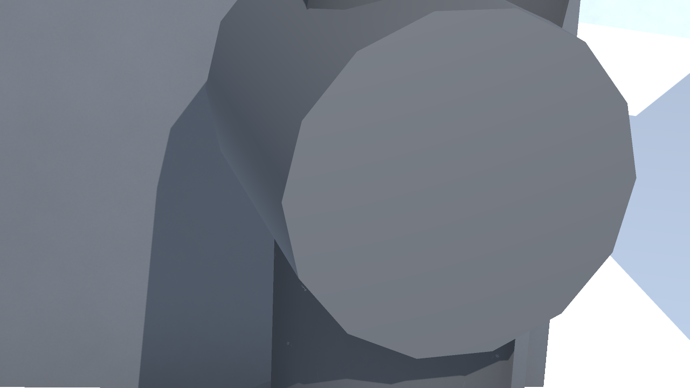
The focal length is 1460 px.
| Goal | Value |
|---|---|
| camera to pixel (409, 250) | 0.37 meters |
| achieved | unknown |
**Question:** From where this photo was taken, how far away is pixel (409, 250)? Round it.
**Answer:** 0.39 meters

